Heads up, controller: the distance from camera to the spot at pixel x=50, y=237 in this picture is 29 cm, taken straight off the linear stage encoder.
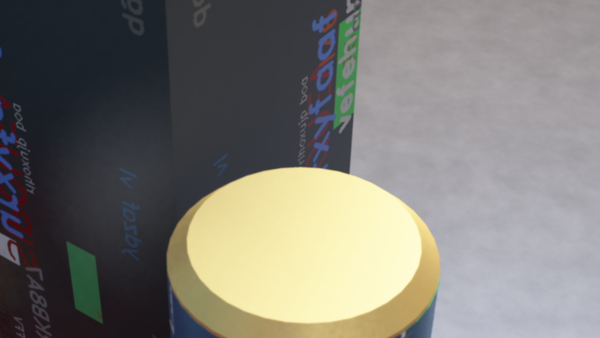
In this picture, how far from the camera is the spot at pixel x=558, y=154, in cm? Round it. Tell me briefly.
The depth of the spot at pixel x=558, y=154 is 195 cm.
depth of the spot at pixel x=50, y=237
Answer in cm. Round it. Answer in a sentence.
The camera depth at the spot at pixel x=50, y=237 is 29 cm.
